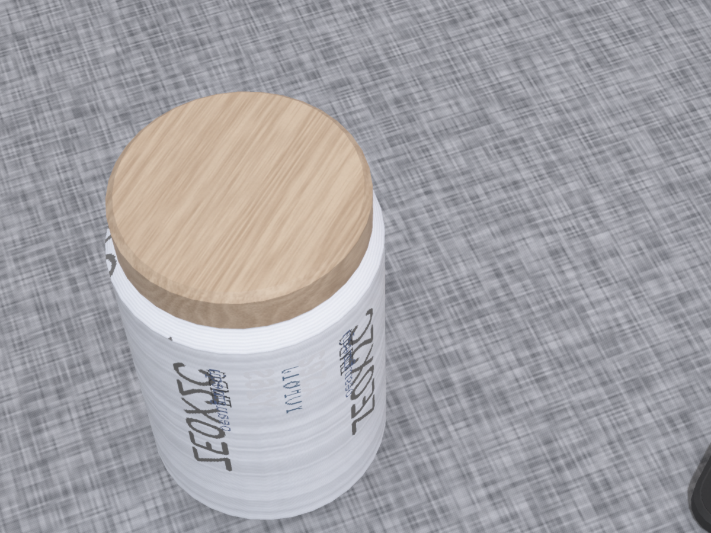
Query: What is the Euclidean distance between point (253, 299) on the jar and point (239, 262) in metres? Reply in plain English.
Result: The straight-line distance between point (253, 299) on the jar and point (239, 262) is 0.011m.
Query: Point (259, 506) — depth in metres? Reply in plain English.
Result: Point (259, 506) sits 0.439m from the camera.
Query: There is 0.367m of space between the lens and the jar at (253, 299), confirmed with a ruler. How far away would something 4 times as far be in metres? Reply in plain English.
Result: Going by the figure you gave, it's 1.468m.
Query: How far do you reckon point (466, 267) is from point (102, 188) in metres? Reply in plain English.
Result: A string stretched from point (466, 267) to point (102, 188) would measure 0.134m.
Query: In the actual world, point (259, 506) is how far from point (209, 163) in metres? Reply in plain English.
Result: The vector from point (259, 506) to point (209, 163) has a length of 0.118m.
